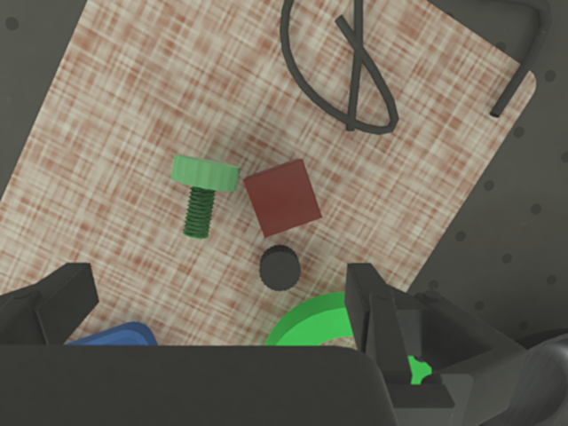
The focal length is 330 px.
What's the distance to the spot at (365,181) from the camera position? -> 0.22 m
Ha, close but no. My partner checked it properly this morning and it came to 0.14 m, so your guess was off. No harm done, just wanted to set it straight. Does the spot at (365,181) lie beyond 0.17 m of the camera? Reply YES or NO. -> NO
